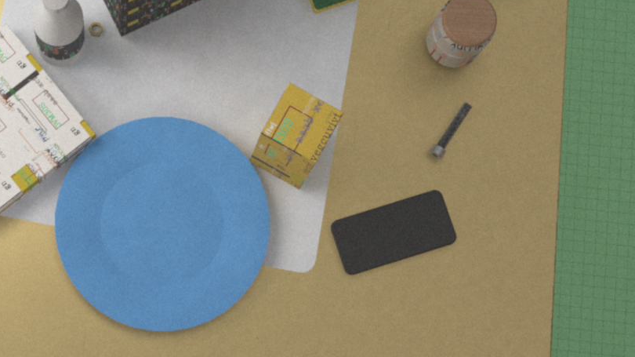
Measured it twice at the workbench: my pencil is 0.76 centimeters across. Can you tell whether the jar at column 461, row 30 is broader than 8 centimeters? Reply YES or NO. NO
